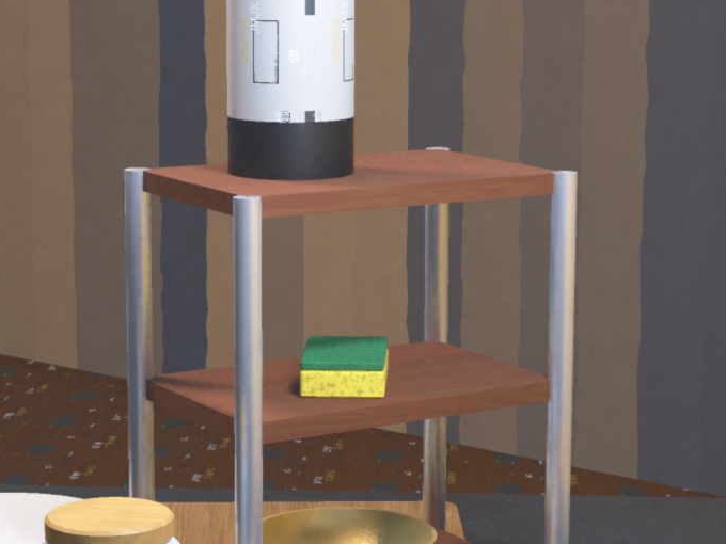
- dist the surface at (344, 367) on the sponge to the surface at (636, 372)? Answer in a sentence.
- My estimate is 2.8 metres.
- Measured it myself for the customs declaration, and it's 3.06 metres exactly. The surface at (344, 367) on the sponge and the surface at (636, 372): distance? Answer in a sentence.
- It's 3.06 metres, as stated.
